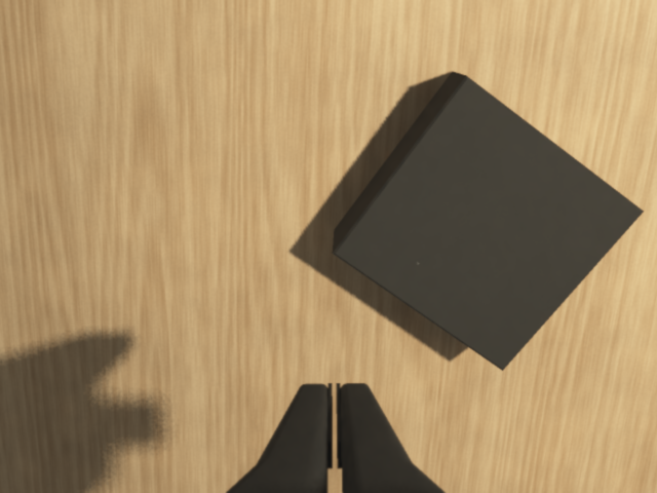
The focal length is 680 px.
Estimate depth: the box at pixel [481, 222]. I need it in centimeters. about 23.2 centimeters
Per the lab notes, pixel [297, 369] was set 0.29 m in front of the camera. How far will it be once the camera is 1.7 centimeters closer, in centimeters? 27.3 centimeters
